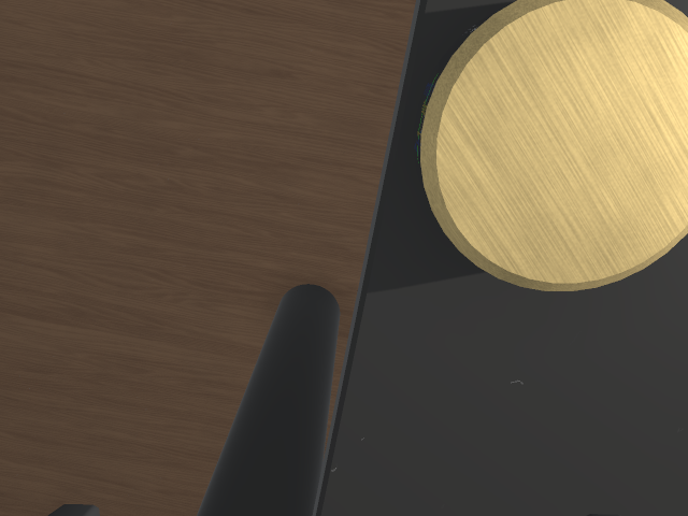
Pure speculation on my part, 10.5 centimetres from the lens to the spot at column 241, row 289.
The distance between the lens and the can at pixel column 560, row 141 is 16.2 centimetres.
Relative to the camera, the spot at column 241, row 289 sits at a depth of 85.9 centimetres.
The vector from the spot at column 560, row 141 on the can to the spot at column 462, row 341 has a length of 8.5 centimetres.
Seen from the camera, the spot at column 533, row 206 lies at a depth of 16.8 centimetres.
